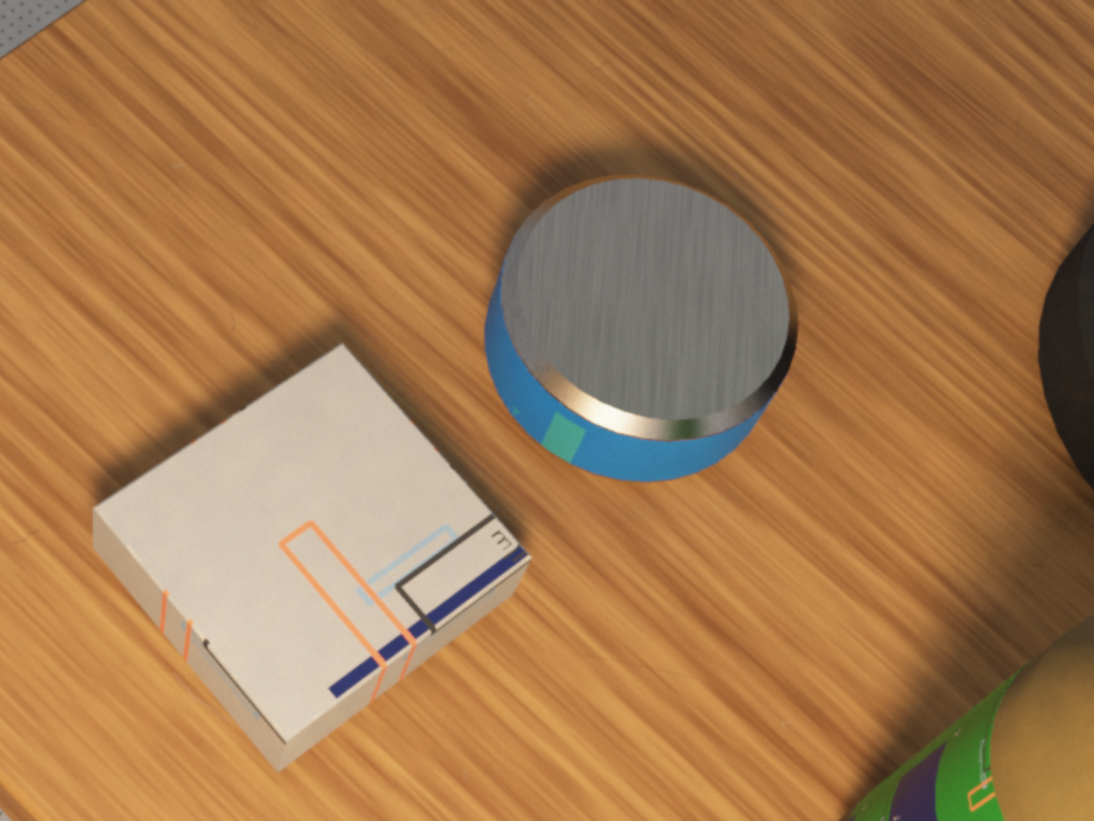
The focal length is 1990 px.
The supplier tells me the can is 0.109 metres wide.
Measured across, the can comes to 0.109 metres.
